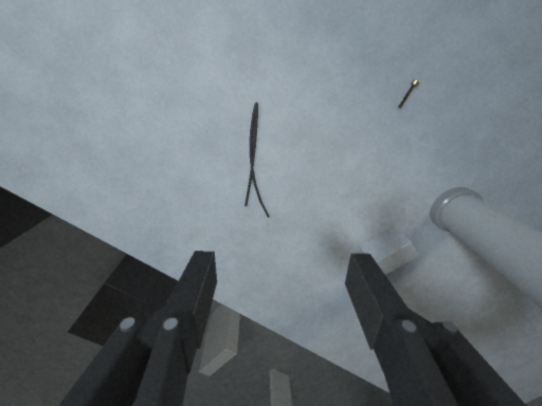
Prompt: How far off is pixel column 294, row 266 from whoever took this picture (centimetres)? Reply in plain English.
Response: Roughly 52.3 centimeters.

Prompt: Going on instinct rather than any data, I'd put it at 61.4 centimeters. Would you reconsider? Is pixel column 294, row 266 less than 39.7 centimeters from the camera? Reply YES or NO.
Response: NO.

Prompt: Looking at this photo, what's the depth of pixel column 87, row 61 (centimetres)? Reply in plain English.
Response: 33.9 centimeters.

